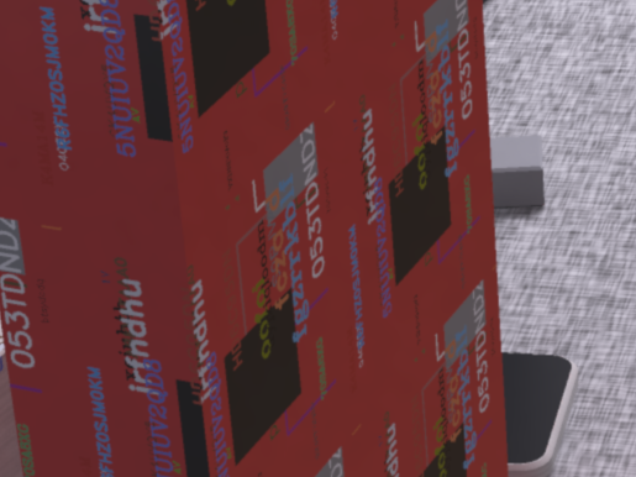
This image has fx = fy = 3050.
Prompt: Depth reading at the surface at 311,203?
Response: 75.6 centimeters.

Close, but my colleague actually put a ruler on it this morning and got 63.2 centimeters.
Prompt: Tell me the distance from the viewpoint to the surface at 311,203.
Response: 63.2 centimeters.

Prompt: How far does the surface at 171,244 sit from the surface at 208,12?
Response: 4.5 centimeters.

